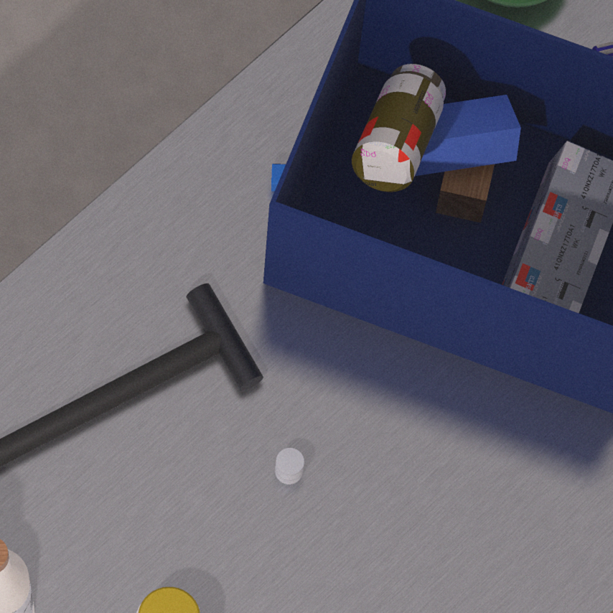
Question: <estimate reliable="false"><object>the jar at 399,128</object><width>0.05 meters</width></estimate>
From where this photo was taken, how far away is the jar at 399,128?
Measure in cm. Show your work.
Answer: Actual span ≈ 6.0 cm
Endpoints: (371, 115), (429, 140)
Apparent span = √((429 - 371)² + (140 - 115)²) = 63 px
Focal length ≈ 3280 px
Depth = focal length × actual span / apparent span = 3280 × 6.0 / 63 = 312.4 cm
